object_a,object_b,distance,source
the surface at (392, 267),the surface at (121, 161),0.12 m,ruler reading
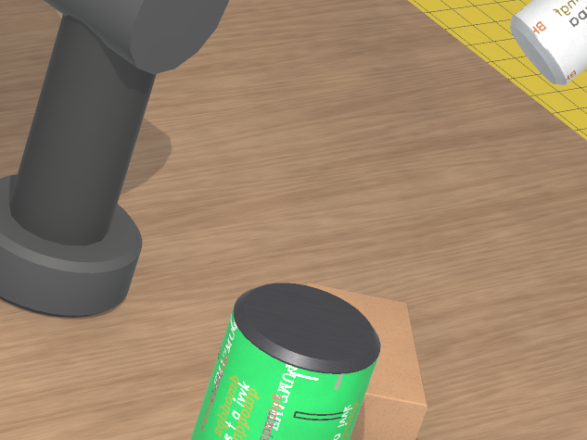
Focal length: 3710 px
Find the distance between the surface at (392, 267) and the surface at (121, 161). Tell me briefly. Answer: 0.12 m
